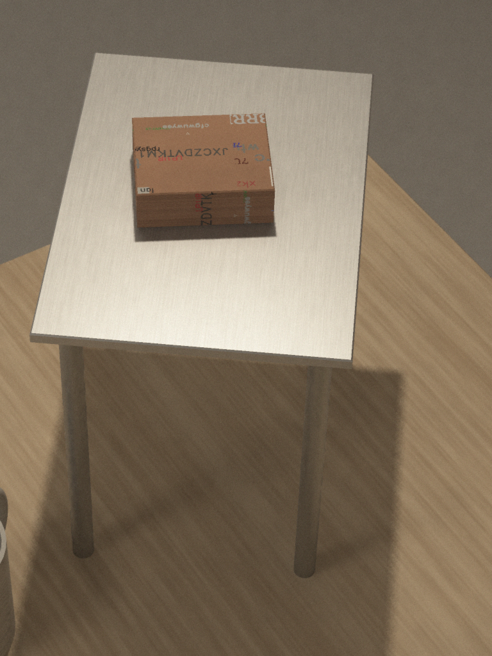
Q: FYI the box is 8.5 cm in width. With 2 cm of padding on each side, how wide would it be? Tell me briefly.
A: That would be 12.5 cm.
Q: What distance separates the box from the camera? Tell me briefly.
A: It's 120.2 cm away.
